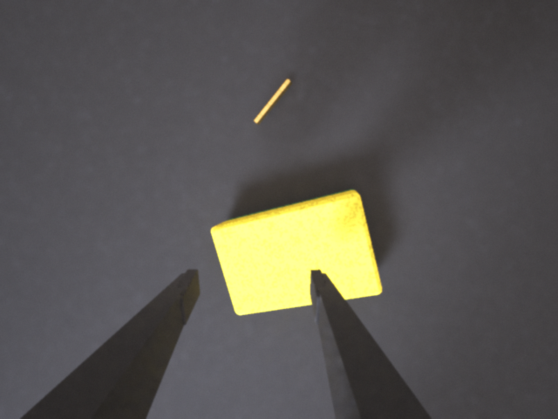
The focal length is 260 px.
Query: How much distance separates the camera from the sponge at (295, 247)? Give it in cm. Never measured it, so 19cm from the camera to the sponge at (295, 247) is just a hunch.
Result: About 14.6 cm.
